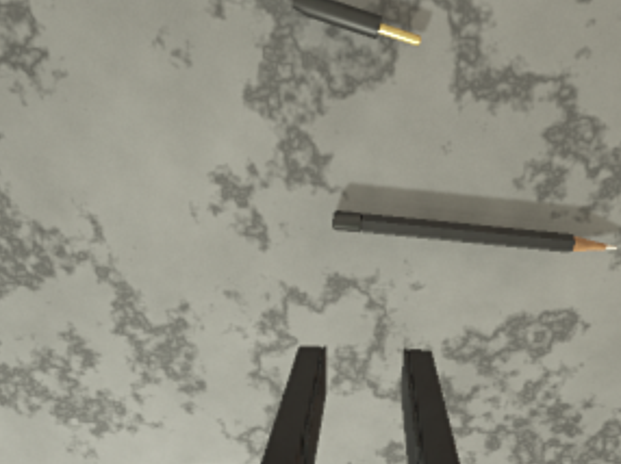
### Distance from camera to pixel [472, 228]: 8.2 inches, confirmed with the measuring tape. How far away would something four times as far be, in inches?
32.8 inches

